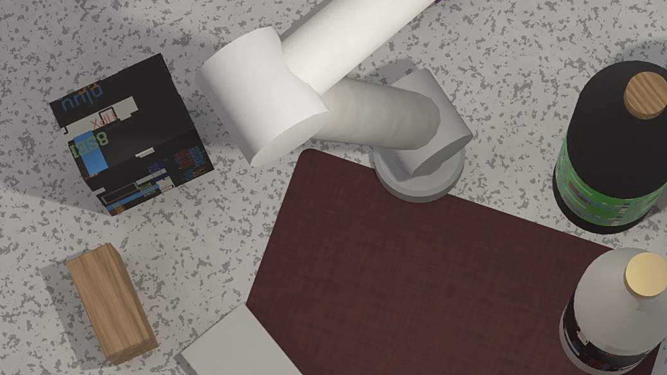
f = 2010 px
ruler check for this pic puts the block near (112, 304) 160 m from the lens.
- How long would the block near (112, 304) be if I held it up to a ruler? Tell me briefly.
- 9 cm.
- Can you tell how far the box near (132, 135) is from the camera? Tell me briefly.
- Somewhere near 153 cm.
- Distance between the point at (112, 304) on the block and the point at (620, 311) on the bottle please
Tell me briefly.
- Around 42 cm, point to point.
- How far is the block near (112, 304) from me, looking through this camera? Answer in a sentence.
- It looks closer to 160 cm, so I'd double-check that 160 m.
